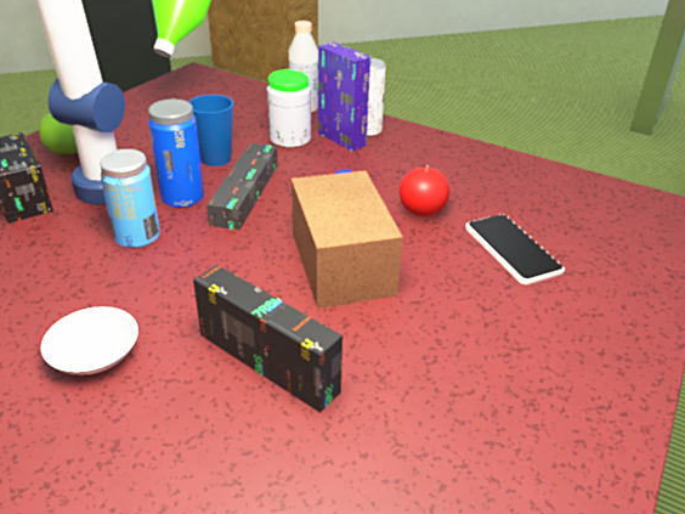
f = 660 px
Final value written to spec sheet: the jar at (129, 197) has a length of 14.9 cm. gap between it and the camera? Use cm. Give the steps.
Physical span ≈ 14.9 cm (your figure)
Opposite edges: (119, 149), (140, 245)
Apparent span = √((140 - 119)² + (245 - 149)²) = 98 px
Distance = focal length × physical span / apparent span = 660 × 14.9 / 98 = 100.3 cm
